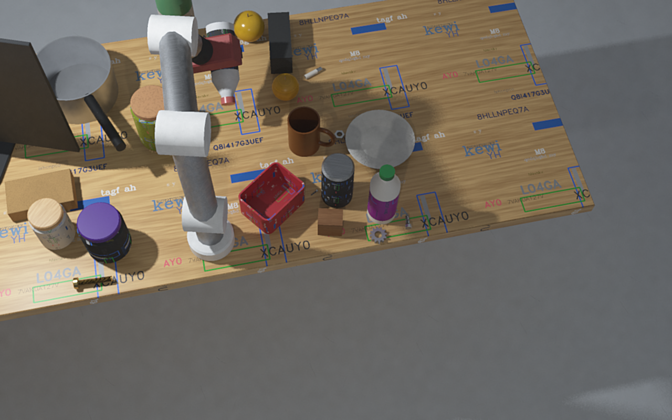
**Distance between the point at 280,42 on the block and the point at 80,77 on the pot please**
My estimate is 0.5 meters.

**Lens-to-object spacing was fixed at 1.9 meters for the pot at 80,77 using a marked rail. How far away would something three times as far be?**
Going by the figure you gave, it's 5.7 meters.

